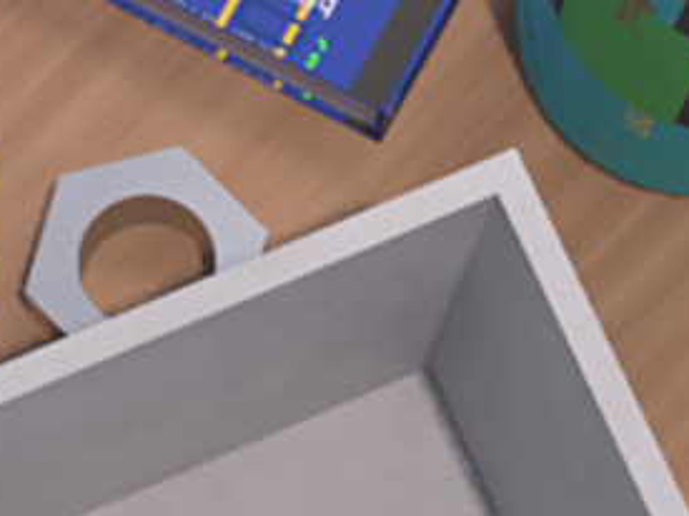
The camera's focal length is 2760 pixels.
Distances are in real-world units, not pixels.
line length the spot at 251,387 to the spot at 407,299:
0.03 m
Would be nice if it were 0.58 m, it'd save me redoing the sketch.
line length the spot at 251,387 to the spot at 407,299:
0.03 m
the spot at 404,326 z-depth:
0.46 m
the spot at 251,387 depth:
0.45 m
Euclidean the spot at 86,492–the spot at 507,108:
0.11 m
